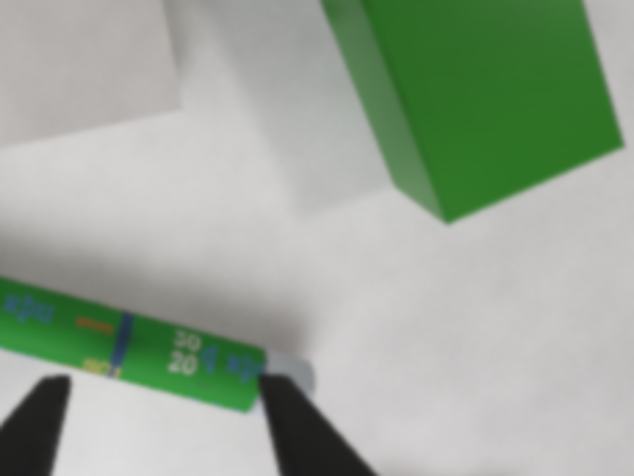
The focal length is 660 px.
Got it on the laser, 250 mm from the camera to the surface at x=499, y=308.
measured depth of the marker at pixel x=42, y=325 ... 193 mm
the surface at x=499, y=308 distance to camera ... 250 mm
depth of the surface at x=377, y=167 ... 224 mm
